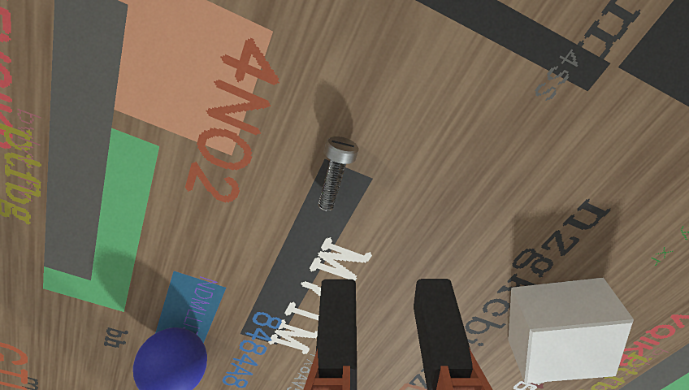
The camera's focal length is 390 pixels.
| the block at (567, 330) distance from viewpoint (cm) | 20.6 |
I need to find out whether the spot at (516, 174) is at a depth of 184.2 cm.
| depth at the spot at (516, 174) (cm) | 19.2 |
